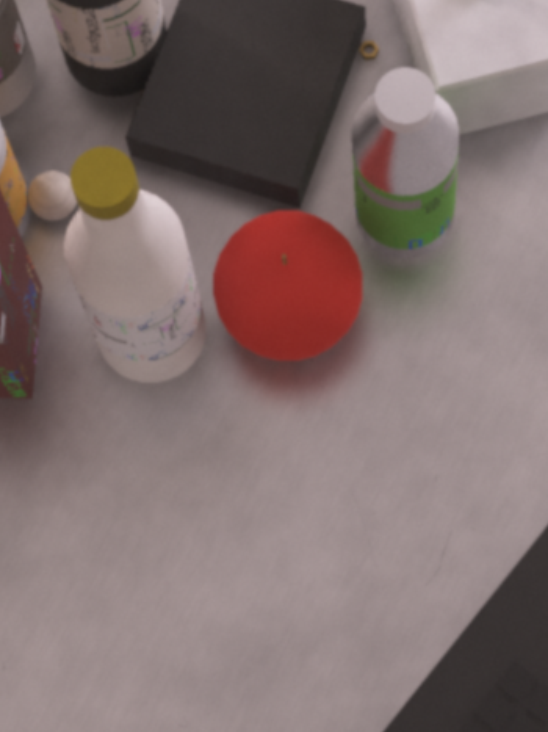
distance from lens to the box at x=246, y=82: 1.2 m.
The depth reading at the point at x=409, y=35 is 1.2 m.
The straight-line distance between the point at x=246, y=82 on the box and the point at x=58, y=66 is 0.1 m.
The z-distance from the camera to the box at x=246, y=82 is 1.2 m.
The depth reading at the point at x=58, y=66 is 1.2 m.
